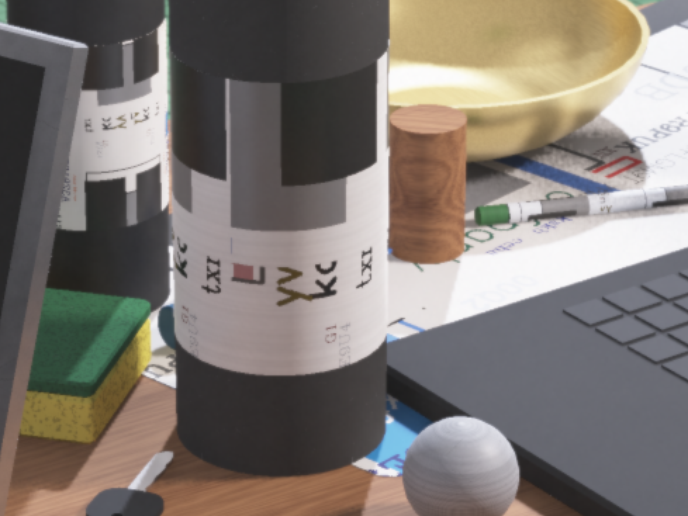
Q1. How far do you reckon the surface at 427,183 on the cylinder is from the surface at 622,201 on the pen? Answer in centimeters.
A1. 9.8 centimeters

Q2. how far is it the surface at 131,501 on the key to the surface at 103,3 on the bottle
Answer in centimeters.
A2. 19.5 centimeters

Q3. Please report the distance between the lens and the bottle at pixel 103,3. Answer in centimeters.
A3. 136.4 centimeters

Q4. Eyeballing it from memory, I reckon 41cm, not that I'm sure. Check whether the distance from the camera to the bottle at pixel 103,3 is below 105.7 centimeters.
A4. no

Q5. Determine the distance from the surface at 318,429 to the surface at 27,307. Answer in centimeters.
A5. 19.6 centimeters

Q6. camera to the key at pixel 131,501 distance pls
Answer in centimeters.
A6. 128.7 centimeters

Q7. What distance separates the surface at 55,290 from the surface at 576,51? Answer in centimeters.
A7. 33 centimeters

